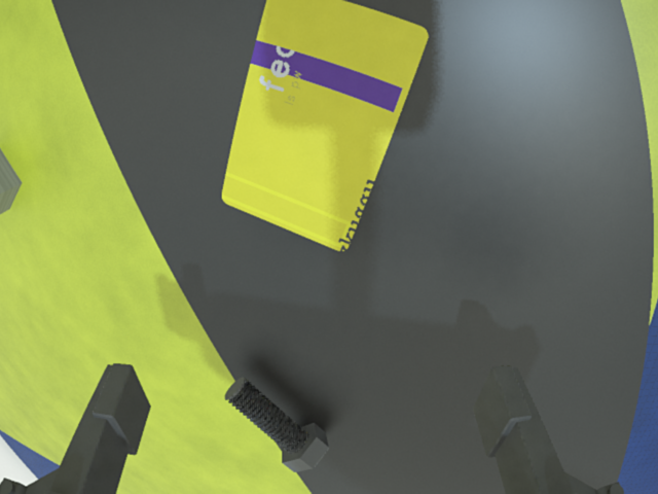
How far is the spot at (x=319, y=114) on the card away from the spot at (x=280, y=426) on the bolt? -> About 152 mm.
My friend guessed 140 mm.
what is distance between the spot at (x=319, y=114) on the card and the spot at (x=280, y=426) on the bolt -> About 152 mm.
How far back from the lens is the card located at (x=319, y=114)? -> About 134 mm.
